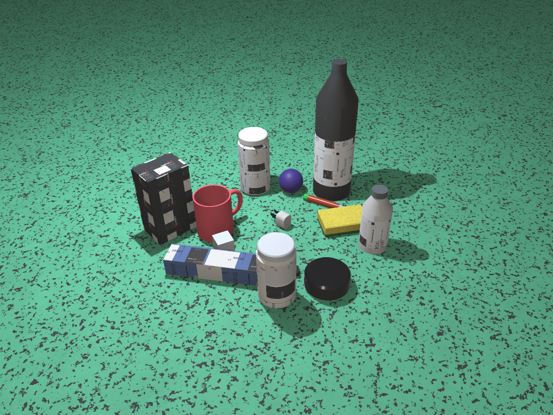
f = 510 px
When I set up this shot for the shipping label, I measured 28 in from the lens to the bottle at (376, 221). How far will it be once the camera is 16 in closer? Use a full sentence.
It works out to 12 in.
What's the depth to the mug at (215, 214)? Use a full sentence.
The mug at (215, 214) is at a depth of 29 in.
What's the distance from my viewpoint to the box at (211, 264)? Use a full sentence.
The camera is separated from the box at (211, 264) by 27 in.
